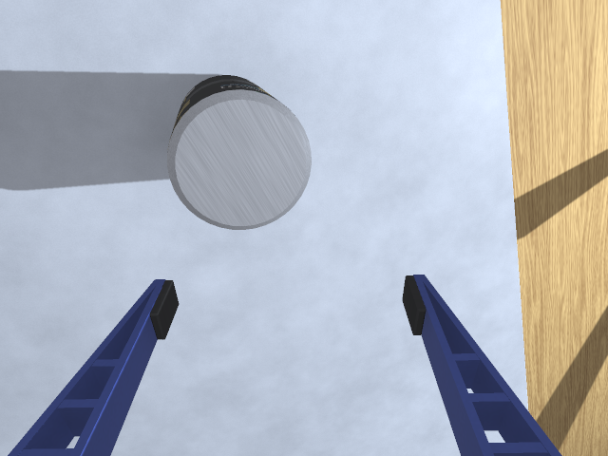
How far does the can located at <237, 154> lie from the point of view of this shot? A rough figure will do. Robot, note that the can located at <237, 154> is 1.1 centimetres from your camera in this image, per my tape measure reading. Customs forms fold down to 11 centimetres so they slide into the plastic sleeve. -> 1.1 centimetres can't be right. It looks like about 20 centimetres.
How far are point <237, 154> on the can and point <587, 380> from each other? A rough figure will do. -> 228 centimetres.
